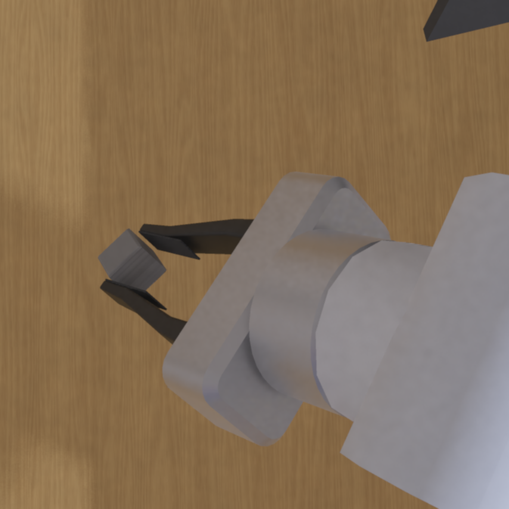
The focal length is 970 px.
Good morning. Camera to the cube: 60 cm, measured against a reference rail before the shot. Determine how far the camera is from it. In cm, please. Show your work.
Distance from the camera ≈ 60.0 cm (as stated)
So the depth is 60.0 cm.
